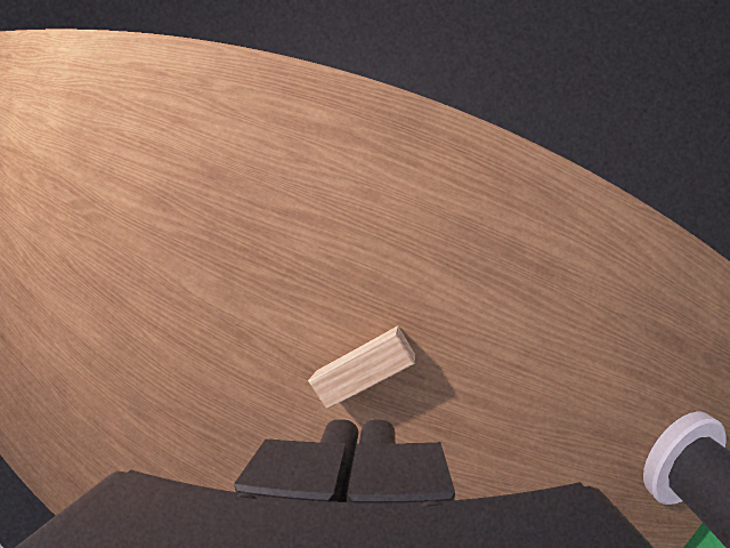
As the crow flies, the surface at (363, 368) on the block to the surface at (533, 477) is 17 centimetres.
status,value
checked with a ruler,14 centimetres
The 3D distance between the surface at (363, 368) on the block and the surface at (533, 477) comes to 14 centimetres.
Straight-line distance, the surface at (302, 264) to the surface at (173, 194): 11 centimetres.
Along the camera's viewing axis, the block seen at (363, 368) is 19 centimetres out.
